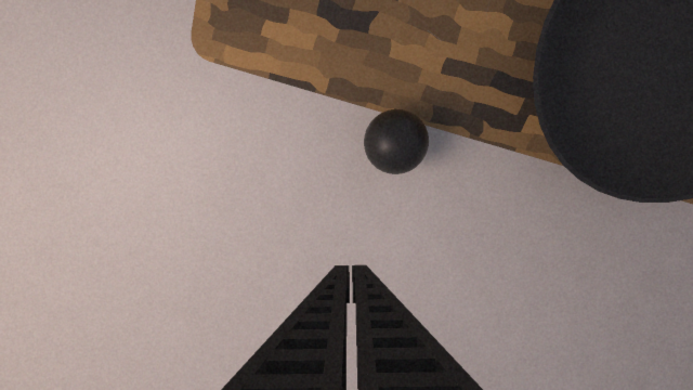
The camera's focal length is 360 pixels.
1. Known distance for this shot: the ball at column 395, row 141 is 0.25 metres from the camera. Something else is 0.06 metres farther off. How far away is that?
0.31 metres
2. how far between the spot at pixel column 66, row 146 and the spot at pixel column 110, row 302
approx. 0.152 metres
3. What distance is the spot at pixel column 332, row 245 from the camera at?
approx. 0.326 metres
